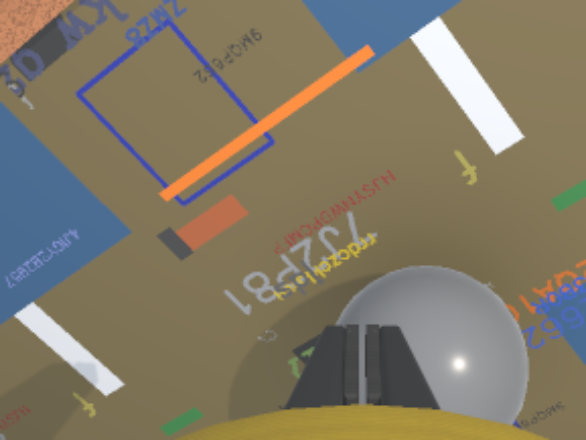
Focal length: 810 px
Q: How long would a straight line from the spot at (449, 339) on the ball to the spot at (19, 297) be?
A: It's about 144 mm.
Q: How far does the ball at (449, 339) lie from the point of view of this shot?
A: Close to 201 mm.
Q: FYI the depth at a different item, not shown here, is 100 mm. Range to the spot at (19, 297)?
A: It's about 269 mm away.
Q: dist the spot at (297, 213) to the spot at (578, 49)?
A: About 92 mm.
